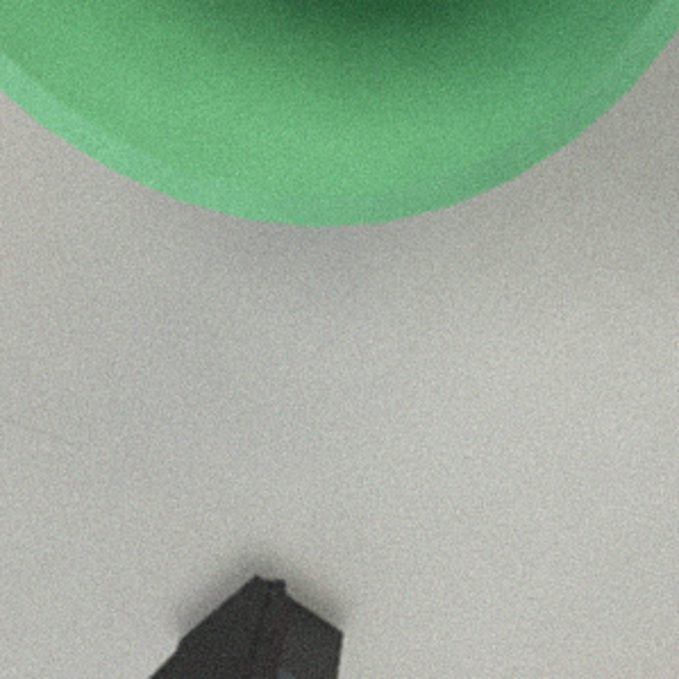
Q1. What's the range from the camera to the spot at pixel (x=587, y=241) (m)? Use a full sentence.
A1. Along the camera's viewing axis, the spot at pixel (x=587, y=241) is 0.174 m out.

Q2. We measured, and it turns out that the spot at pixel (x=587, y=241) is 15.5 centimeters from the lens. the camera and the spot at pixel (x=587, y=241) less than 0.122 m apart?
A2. no

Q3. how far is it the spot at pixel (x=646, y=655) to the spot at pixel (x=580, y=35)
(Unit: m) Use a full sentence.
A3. As the crow flies, the spot at pixel (x=646, y=655) to the spot at pixel (x=580, y=35) is 0.166 m.

